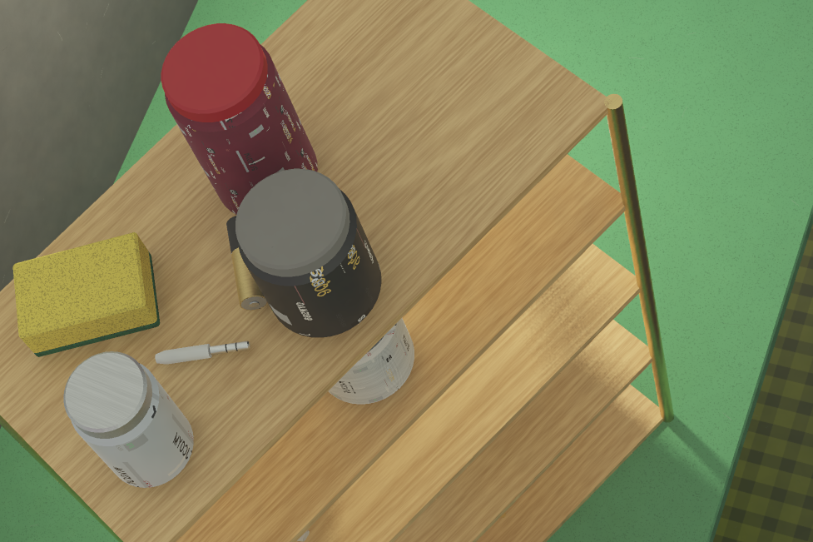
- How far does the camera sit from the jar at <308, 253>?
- approx. 1.21 metres
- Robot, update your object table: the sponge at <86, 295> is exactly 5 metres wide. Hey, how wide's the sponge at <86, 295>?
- That 5 metres doesn't fit this picture. I'd estimate 0.07 metres.
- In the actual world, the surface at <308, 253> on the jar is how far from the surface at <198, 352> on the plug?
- approx. 0.15 metres
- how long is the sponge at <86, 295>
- approx. 0.1 metres
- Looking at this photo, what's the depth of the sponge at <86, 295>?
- approx. 1.33 metres
